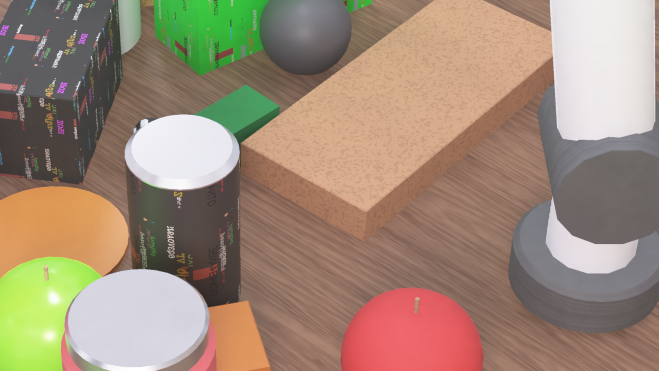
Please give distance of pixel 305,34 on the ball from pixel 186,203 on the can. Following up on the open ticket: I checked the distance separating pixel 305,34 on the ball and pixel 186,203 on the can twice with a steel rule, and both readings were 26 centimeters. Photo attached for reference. 26 centimeters
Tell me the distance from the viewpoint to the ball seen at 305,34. 116 centimeters
